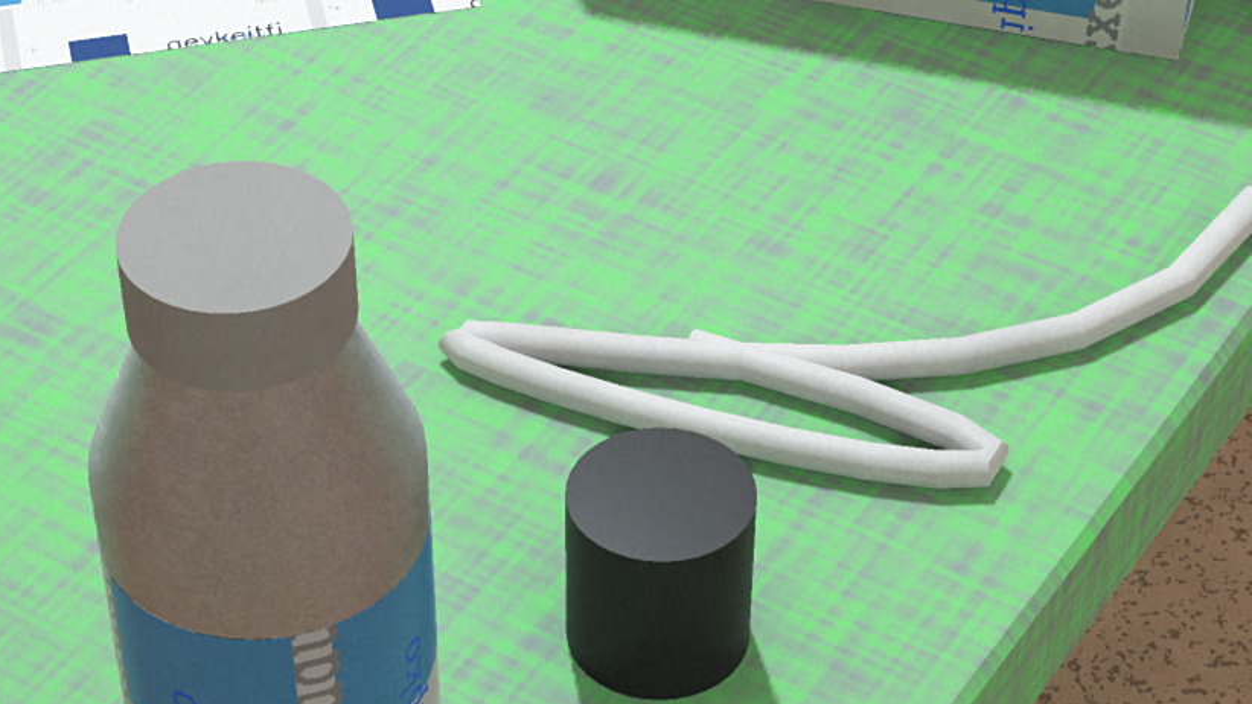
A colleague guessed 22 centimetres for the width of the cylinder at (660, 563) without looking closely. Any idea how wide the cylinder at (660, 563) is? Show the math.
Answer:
Distance from the camera ≈ 49.1 cm
Edges: (565, 564), (753, 564)
Apparent span = 753 - 565 = 188 px
Focal length ≈ 3120 px
True span = distance from the camera · apparent span / focal length = 49.1 · 188 / 3120 = 3.0 cm
